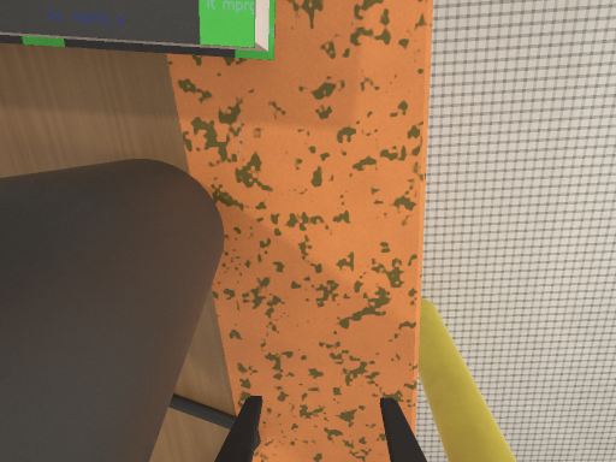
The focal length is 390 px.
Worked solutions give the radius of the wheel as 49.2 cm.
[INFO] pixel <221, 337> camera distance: 13.7 cm
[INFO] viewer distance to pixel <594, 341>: 94.6 cm
